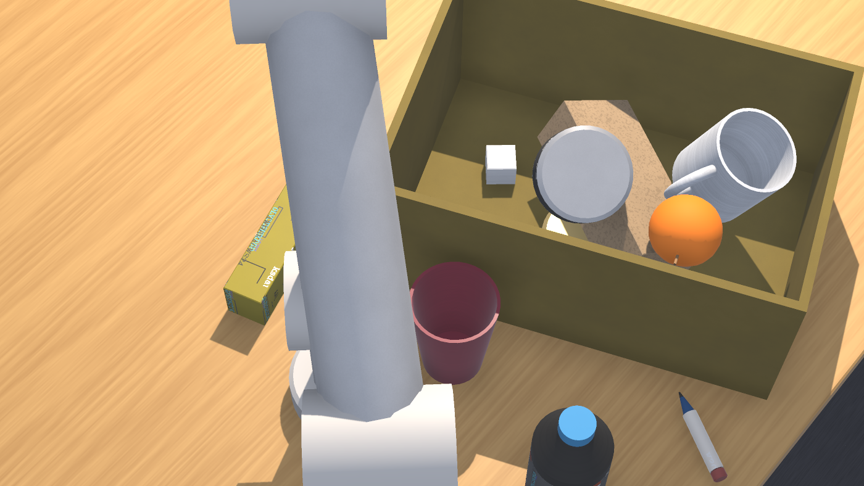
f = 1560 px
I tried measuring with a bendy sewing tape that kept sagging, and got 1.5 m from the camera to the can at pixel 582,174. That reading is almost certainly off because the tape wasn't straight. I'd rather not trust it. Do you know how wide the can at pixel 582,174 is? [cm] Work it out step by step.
Depth ≈ 135.5 cm
Opposite edges: (532, 174), (632, 174)
Size in pixels = 632 - 532 = 100 px
True size = depth × size in pixels / focal length = 135.5 × 100 / 1560 = 8.7 cm
